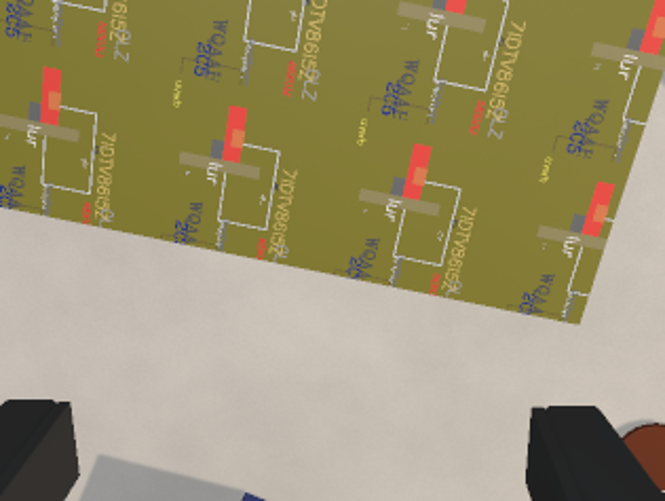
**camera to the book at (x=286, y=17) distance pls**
0.183 m

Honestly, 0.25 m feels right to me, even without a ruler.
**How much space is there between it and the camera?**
0.183 m

